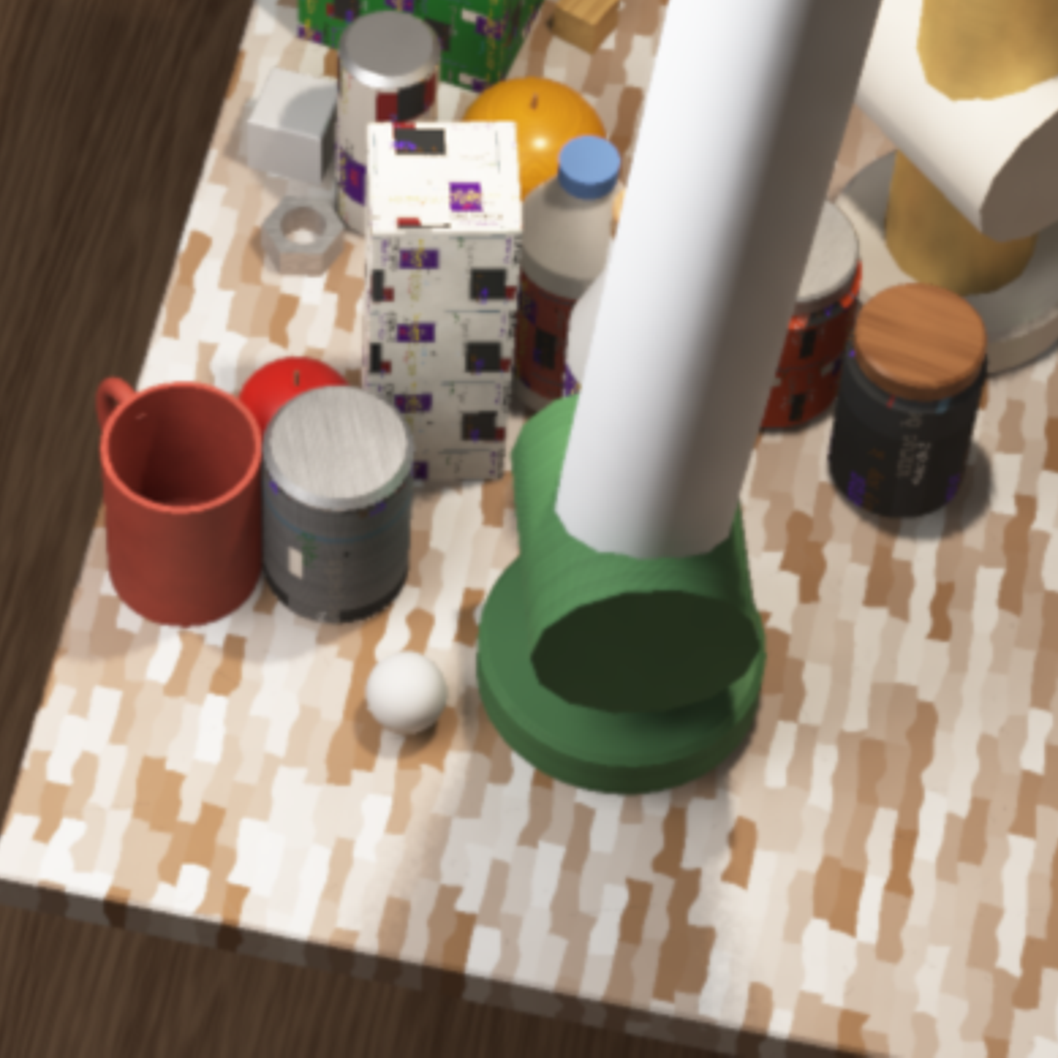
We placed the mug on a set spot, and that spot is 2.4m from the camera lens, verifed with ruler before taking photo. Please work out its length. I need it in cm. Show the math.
Distance = 240.0 cm (as stated)
Edges: (178, 382), (178, 626)
Size in the image = 626 - 382 = 244 px
Focal length ≈ 4220 px
True size = distance × size in the image / focal length = 240.0 × 244 / 4220 = 13.9 cm
